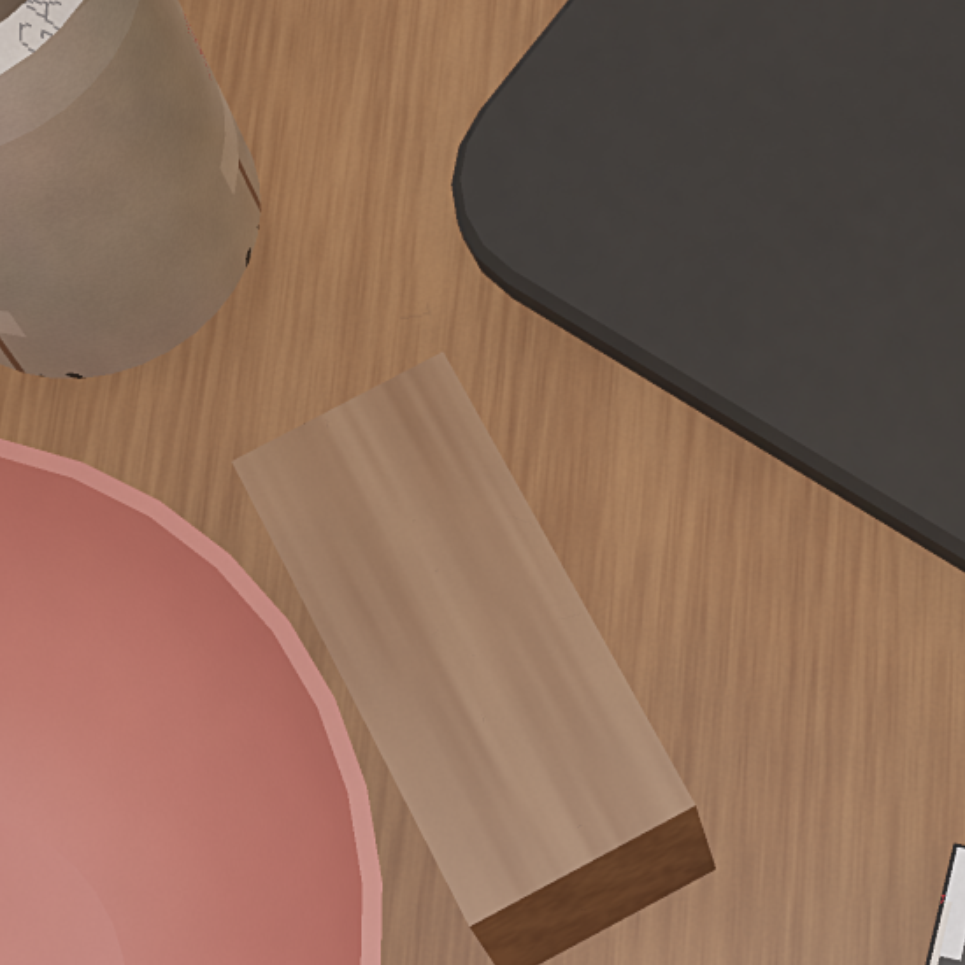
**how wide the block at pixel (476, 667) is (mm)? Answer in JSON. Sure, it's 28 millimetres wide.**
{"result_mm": 28}

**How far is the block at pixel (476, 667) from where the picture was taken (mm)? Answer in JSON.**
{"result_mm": 327}

